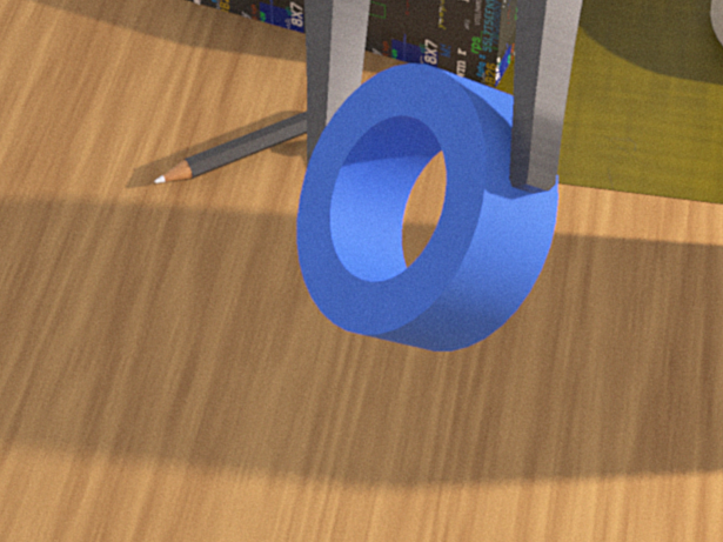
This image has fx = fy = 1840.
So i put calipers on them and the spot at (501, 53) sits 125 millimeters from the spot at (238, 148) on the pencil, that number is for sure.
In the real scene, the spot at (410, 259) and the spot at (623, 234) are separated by 89 millimeters, point to point.
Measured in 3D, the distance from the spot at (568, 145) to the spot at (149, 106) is 184 millimeters.
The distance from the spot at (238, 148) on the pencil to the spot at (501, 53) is 125 millimeters.
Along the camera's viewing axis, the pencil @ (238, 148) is 779 millimeters out.
